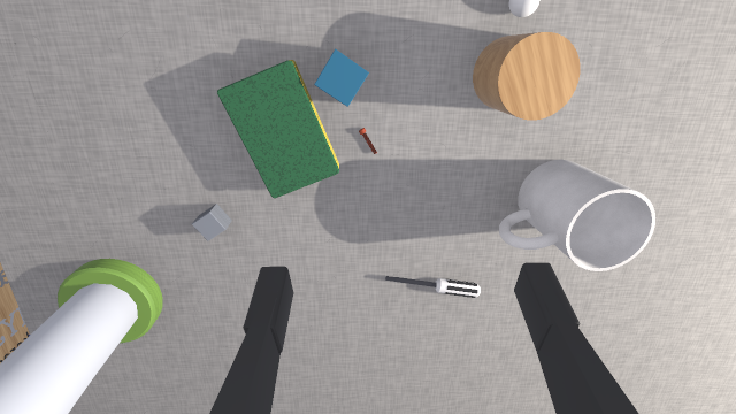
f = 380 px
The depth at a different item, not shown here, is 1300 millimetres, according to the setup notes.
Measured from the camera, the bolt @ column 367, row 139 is 339 millimetres away.
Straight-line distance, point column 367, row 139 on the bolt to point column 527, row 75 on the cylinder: 138 millimetres.
